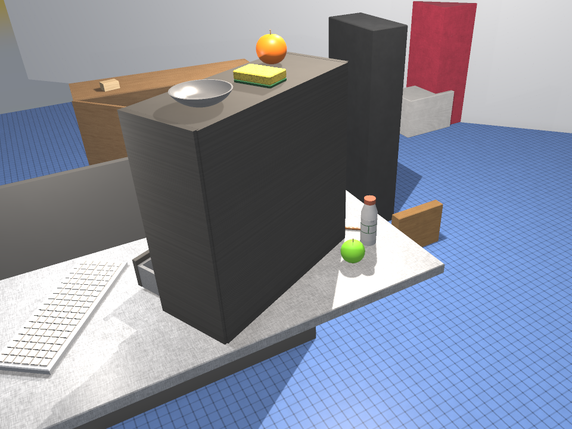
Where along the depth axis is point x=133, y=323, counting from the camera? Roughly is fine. 115 cm
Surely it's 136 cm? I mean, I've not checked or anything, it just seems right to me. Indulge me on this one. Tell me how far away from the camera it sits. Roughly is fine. 115 cm
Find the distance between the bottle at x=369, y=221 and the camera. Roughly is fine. 132 cm
